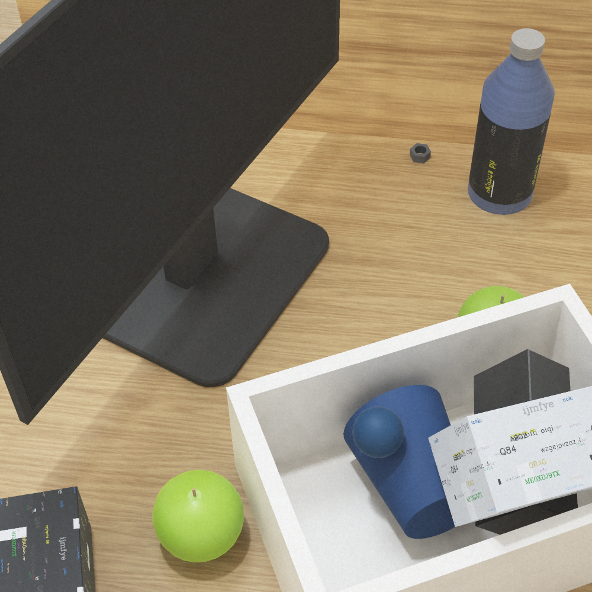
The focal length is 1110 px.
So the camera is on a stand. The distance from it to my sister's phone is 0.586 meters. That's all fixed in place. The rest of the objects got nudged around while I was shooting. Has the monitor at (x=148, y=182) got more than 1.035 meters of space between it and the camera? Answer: no
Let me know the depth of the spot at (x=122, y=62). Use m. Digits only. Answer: 0.793
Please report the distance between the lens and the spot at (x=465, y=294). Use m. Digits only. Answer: 1.071
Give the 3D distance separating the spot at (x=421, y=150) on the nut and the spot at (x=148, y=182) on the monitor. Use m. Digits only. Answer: 0.393
